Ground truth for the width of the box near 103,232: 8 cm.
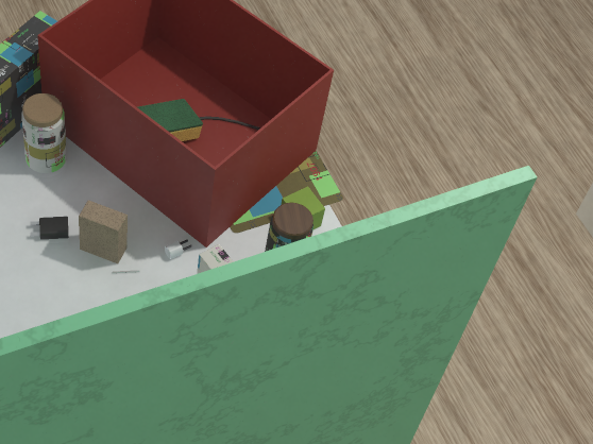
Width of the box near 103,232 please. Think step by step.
Actual size = 8.0 cm, as given
There's nothing to calculate: the width is 8.0 cm.
